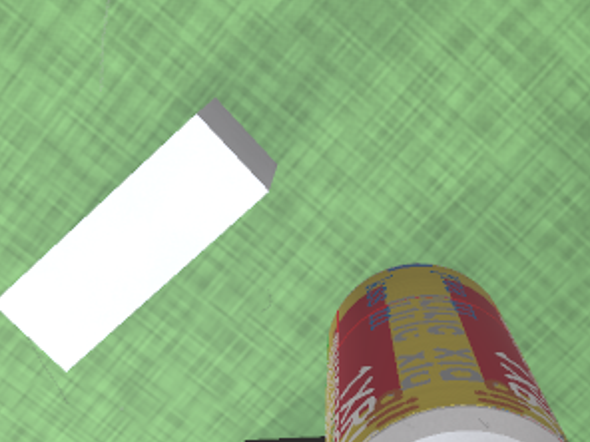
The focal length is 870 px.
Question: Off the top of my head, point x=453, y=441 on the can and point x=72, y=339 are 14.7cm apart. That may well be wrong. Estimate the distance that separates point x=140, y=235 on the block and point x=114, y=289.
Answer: 2cm

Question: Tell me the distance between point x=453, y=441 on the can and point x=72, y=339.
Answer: 13.5cm

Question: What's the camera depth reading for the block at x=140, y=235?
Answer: 26.9cm

